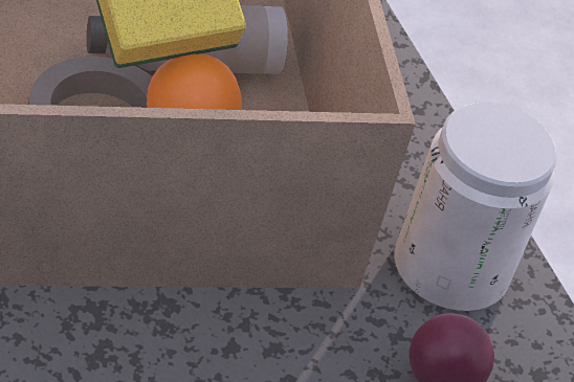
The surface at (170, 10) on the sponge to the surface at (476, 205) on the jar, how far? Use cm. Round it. About 26cm.
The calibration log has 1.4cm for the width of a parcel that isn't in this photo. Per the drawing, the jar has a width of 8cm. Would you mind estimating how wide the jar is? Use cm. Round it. 8cm.
